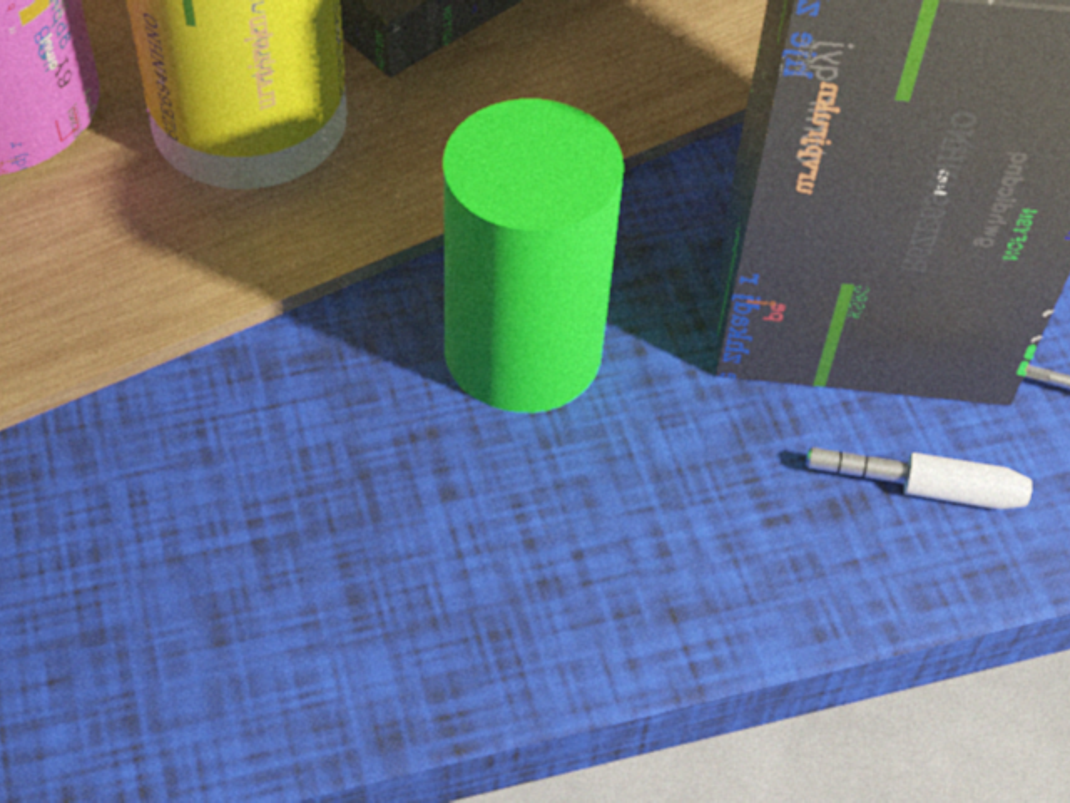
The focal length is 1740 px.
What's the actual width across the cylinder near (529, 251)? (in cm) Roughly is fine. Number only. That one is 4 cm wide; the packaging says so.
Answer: 4
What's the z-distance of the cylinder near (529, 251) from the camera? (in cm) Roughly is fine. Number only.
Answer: 40
